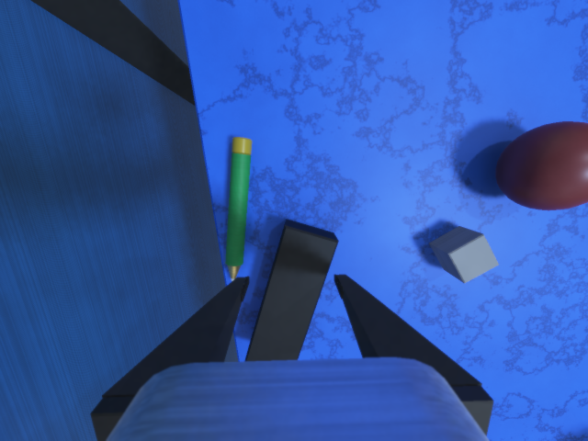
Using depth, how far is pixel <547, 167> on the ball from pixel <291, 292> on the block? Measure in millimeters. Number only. 177
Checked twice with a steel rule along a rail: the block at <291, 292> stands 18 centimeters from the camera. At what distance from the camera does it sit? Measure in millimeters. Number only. 180
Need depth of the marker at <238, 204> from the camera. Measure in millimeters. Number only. 180
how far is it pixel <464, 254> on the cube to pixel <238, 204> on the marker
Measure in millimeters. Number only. 166
